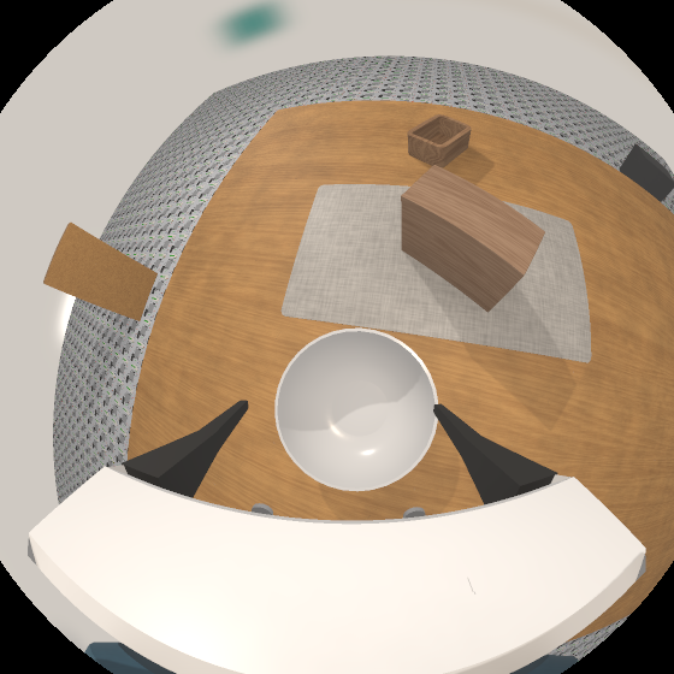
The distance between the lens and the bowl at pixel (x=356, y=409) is 263 mm.
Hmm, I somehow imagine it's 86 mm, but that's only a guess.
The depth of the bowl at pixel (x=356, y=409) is 263 mm.
